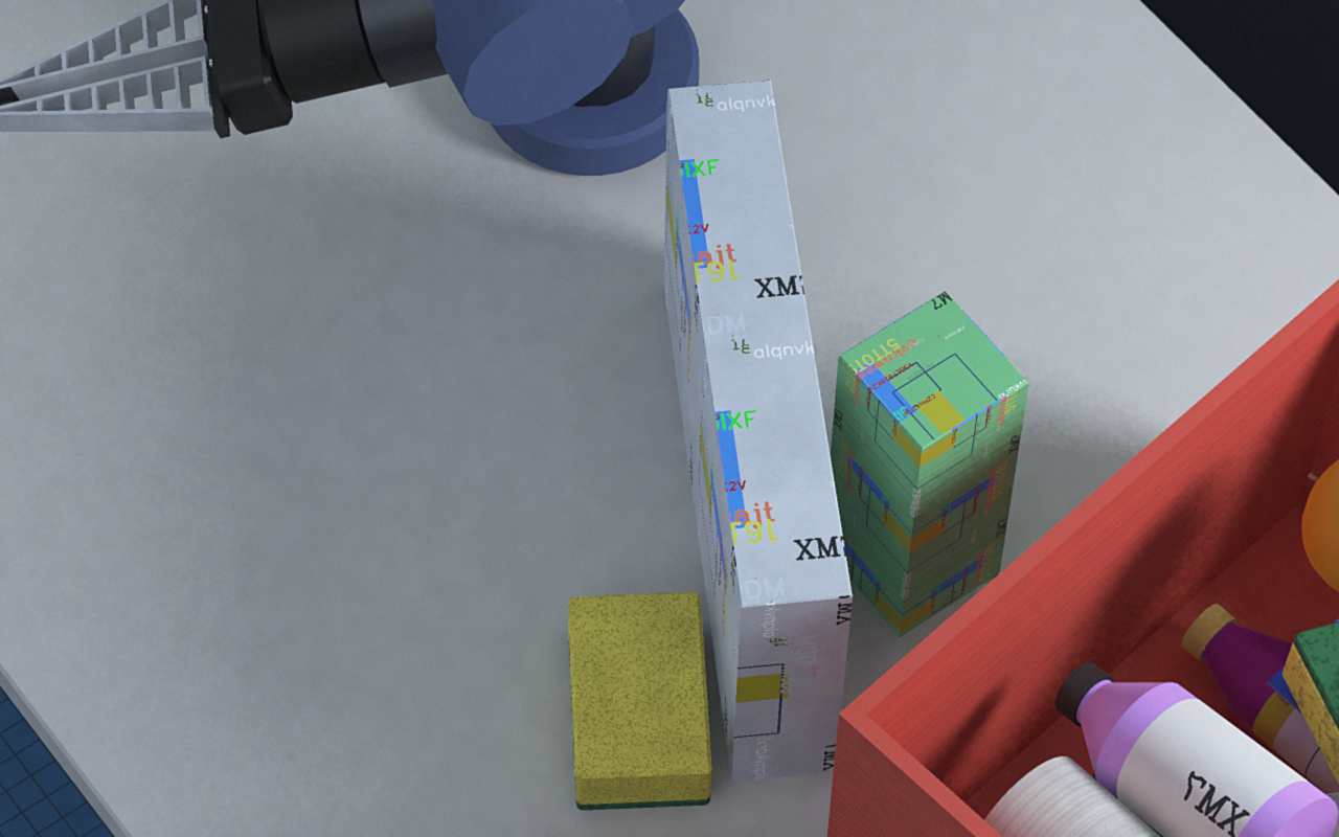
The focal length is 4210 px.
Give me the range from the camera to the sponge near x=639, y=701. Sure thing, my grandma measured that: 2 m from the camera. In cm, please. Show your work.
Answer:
Depth ≈ 200.0 cm (your figure)
No estimate is needed, so the answer is 200.0 cm.
